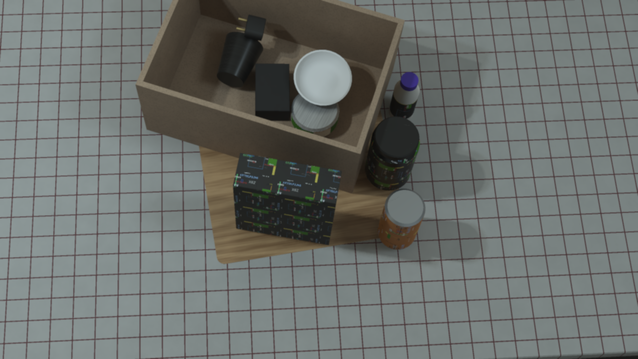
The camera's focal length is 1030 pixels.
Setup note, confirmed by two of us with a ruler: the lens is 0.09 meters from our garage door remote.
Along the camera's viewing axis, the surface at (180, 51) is 1.84 meters out.
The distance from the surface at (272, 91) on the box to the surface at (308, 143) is 0.19 meters.
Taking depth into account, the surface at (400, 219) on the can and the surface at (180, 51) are 0.52 meters apart.
